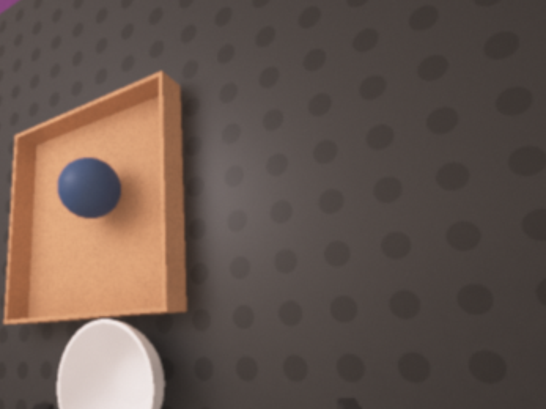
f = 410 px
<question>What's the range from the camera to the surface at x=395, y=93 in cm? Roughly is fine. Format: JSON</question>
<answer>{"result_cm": 36}</answer>
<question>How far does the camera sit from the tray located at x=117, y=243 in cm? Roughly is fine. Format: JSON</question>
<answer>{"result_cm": 44}</answer>
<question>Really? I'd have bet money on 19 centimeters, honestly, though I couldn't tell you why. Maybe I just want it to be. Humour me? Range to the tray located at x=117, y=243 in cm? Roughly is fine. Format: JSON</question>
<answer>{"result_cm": 44}</answer>
